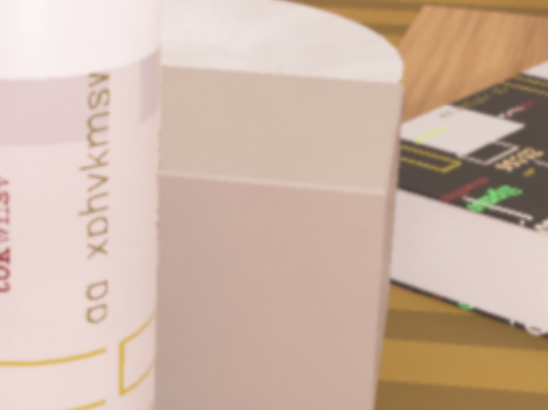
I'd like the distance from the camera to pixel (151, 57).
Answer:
30.2 centimetres
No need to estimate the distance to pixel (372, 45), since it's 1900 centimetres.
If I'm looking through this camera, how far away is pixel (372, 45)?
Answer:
About 60.5 centimetres, going by the photo. Is 1900 centimetres a typo?
